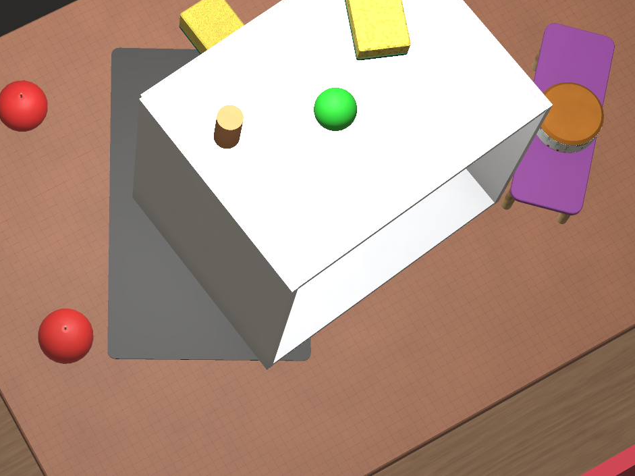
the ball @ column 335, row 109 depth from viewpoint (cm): 224
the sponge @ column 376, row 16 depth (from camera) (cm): 230
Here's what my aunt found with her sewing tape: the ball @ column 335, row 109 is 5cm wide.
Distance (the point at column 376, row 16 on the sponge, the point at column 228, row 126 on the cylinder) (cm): 24
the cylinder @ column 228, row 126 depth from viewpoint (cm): 235
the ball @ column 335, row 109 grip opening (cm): 5
